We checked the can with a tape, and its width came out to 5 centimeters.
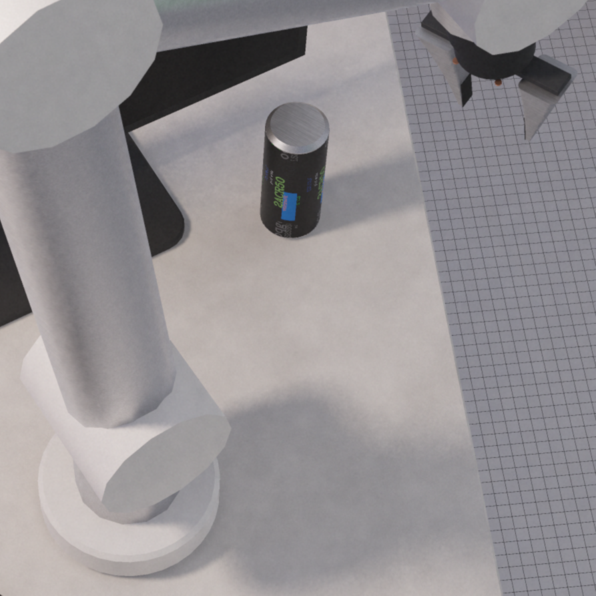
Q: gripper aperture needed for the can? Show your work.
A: Actual size = 5.0 cm, as given
So the width is 5.0 cm.
